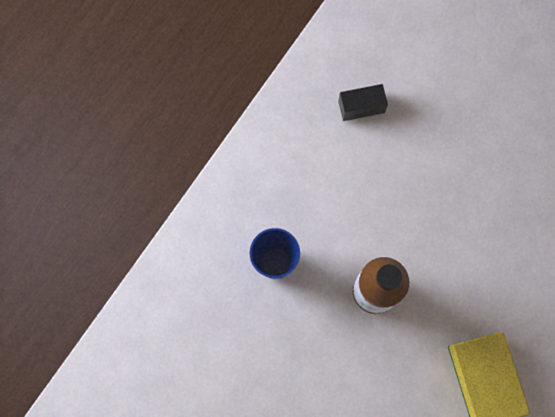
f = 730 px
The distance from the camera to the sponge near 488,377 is 96.4 cm.
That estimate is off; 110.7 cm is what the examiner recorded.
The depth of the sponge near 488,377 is 110.7 cm.
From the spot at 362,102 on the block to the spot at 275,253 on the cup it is 28.9 cm.
